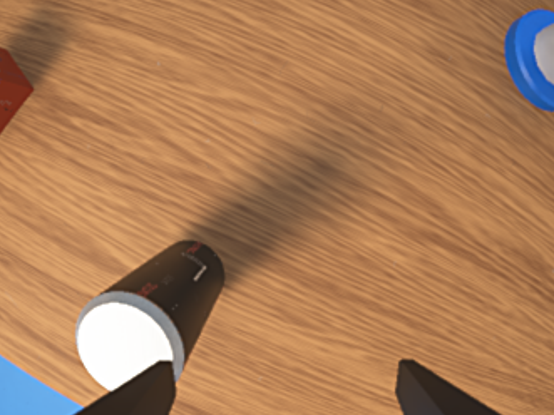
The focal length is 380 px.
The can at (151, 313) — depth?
Roughly 145 mm.

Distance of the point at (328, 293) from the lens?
Roughly 279 mm.

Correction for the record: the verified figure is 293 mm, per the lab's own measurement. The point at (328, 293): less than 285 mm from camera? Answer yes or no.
No.

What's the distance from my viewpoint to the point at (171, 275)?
Roughly 195 mm.

